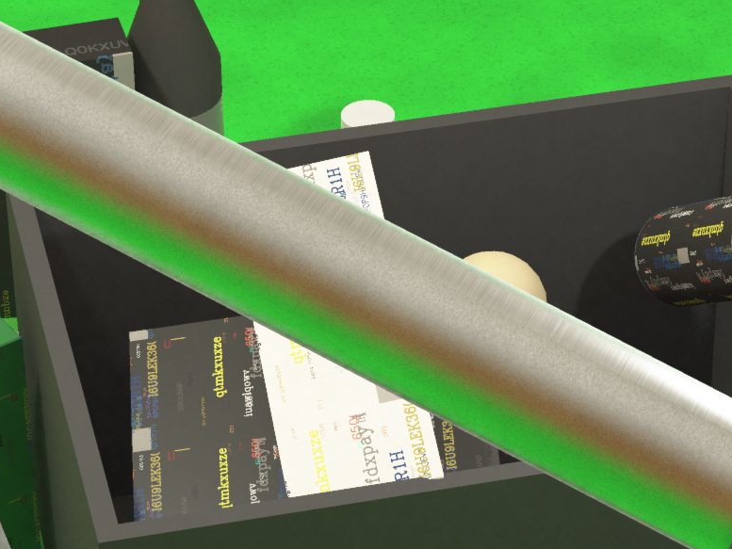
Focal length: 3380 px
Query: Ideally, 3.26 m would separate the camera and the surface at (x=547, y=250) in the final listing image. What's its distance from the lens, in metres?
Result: 1.85
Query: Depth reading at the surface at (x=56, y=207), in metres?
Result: 1.24
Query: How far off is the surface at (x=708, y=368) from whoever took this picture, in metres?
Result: 1.92
